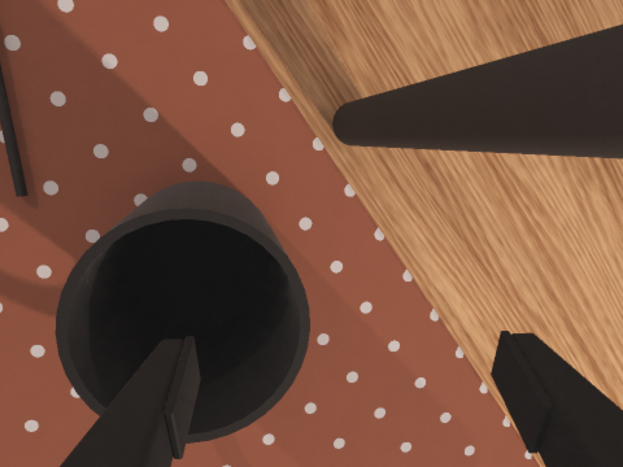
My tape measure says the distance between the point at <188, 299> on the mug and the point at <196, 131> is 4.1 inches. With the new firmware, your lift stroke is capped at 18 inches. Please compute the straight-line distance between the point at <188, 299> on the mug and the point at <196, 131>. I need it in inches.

4.1 inches

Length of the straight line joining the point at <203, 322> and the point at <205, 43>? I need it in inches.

About 6.7 inches

